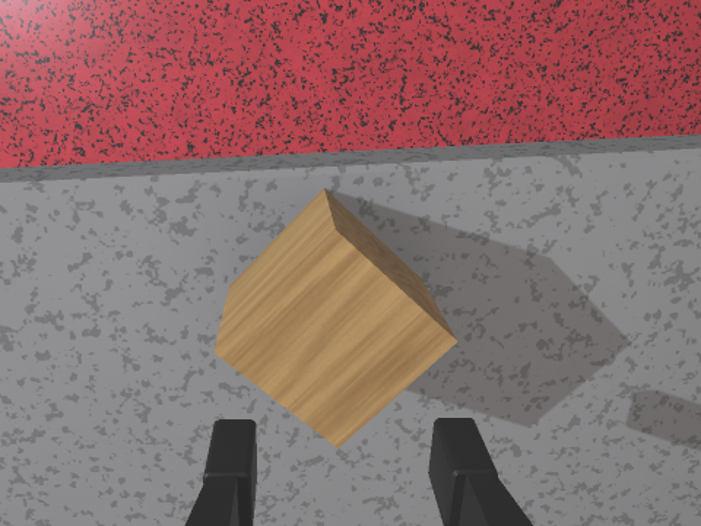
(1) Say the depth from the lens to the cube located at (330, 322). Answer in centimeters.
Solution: About 14.7 cm.
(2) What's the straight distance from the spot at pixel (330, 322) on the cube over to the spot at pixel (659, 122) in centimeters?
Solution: Roughly 121.8 cm.
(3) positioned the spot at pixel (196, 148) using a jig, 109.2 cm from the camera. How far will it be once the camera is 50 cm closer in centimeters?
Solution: It works out to 59.2 cm.
